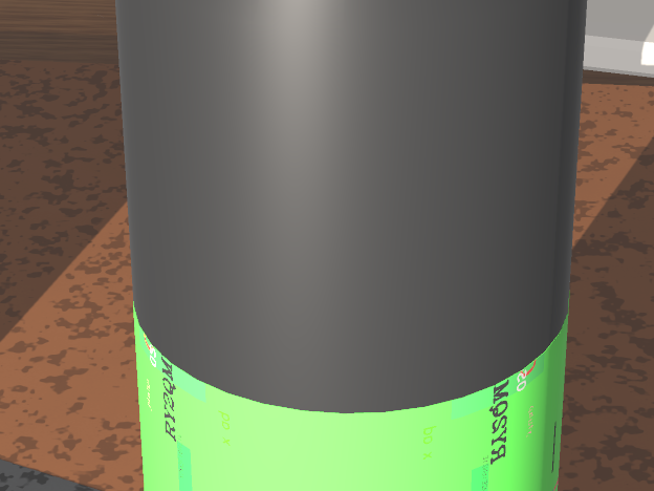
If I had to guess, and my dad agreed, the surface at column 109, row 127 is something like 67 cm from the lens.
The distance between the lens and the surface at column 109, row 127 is 84 cm.
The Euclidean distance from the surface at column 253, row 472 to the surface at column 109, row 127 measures 44 cm.
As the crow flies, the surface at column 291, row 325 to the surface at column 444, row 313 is 3 cm.
